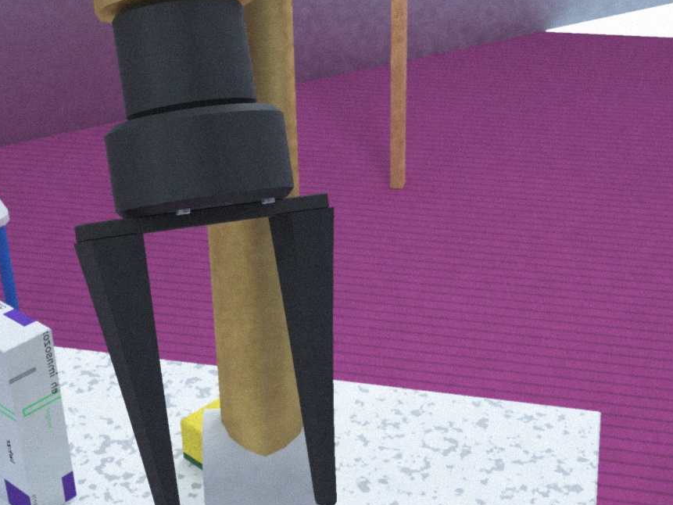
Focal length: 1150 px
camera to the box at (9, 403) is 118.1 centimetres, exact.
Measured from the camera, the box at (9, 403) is 118.1 centimetres away.
